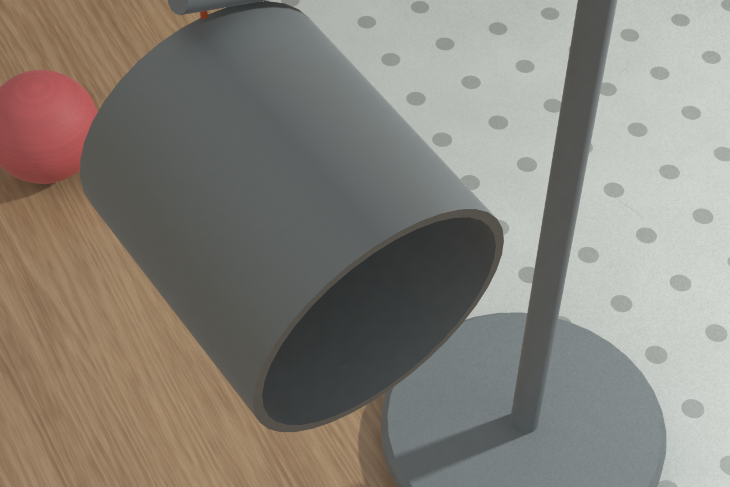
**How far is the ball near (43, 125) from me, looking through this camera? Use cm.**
That's 84.7 cm.

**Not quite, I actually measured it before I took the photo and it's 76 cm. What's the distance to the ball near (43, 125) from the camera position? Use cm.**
That's 76 cm.

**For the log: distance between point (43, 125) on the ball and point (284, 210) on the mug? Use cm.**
41.9 cm

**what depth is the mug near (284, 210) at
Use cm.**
Depth: 36.7 cm.

